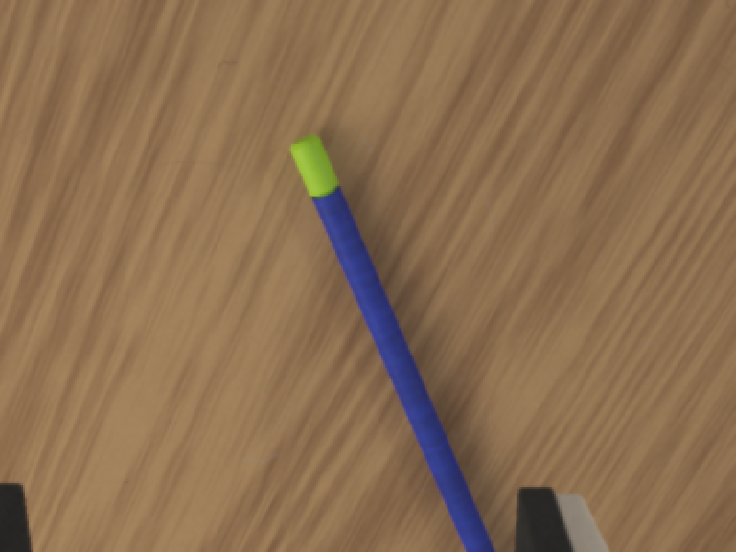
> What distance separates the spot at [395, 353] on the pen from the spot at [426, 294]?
approx. 1.6 centimeters
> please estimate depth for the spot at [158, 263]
approx. 24 centimeters
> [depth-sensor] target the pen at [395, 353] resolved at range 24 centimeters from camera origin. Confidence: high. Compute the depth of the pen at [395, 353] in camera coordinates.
24 centimeters
